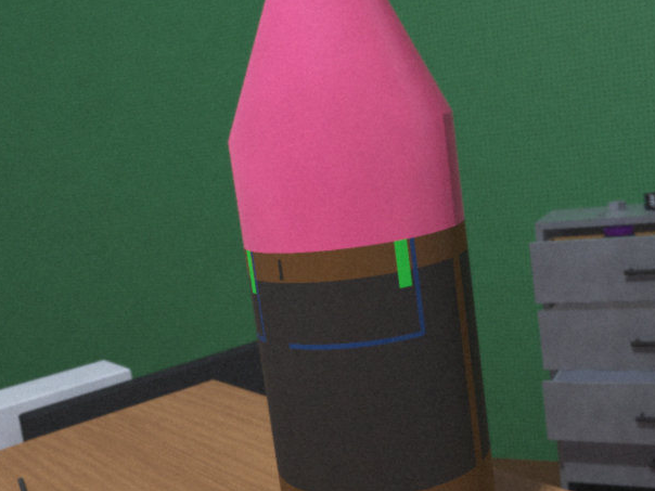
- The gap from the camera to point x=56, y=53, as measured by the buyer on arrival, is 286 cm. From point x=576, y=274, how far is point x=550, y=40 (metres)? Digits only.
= 0.741
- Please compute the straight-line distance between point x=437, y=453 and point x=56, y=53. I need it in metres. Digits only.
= 2.856
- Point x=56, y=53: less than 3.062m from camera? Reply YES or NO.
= YES
